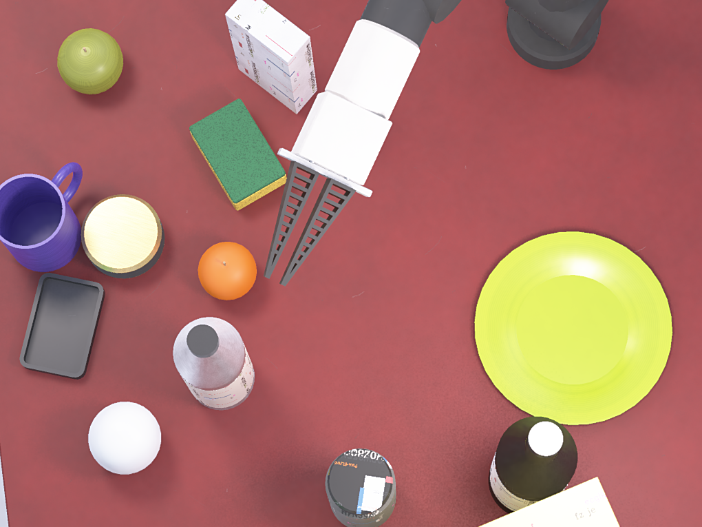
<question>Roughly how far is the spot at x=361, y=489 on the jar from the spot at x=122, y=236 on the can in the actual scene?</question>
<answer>about 39cm</answer>
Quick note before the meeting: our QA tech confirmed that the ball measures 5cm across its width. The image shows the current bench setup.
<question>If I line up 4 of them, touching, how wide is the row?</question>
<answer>20cm</answer>
